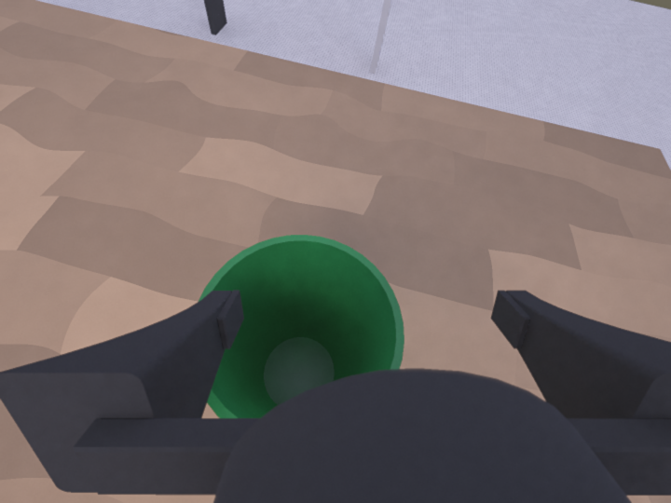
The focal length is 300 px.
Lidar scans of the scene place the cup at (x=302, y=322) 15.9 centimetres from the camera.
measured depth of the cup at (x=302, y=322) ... 15.9 centimetres.
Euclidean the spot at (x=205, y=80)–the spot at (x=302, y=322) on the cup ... 26.4 centimetres.
